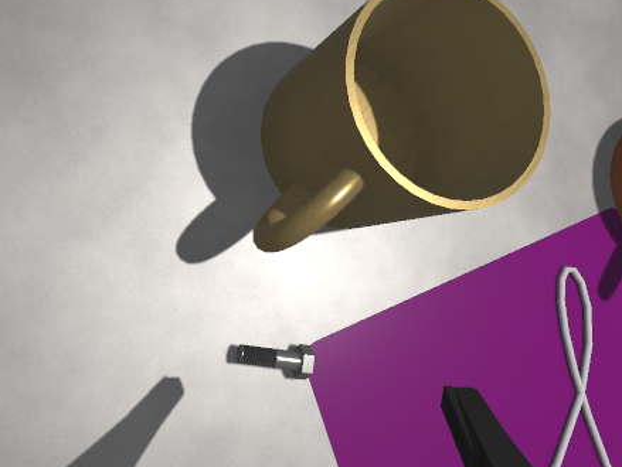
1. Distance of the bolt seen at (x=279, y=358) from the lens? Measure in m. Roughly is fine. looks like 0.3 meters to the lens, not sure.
0.24 meters
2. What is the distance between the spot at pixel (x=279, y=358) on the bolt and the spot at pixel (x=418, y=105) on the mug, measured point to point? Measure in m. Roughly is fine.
0.14 meters
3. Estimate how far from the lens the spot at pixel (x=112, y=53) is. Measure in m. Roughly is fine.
0.23 meters
